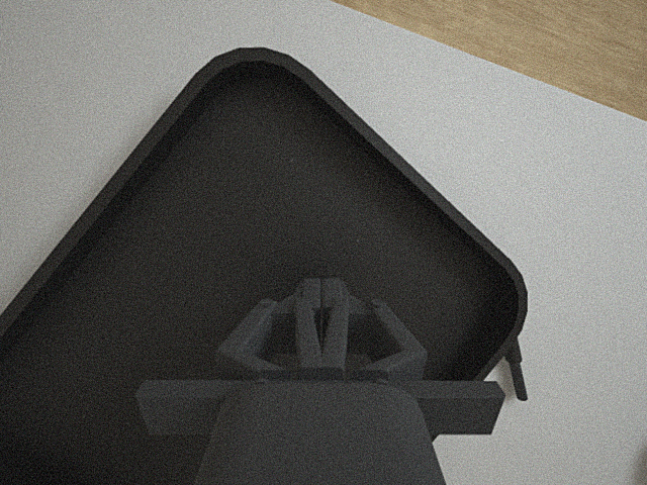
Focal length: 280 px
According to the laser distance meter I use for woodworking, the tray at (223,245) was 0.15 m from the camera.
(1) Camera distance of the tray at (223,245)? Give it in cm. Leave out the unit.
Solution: 15
